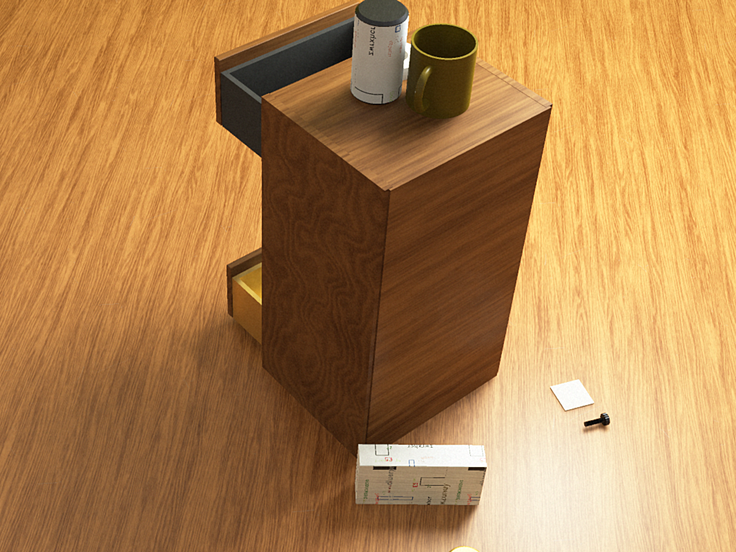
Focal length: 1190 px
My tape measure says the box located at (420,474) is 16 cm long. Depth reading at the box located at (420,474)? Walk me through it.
True size = 16.0 cm, as given
Edges: (355, 474), (485, 475)
Size in the image = sqrt((485 - 355)^2 + (475 - 474)^2) = 130 px
Distance from the camera = focal length * true size / size in the image = 1190 * 16.0 / 130 = 146.5 cm
